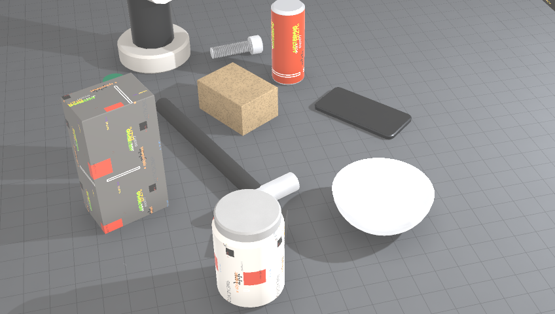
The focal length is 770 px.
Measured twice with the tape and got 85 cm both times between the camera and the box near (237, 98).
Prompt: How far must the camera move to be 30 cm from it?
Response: Going by the figure you gave, it's 55 cm.

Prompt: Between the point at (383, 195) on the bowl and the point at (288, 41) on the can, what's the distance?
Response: Straight line: 23.4 cm.

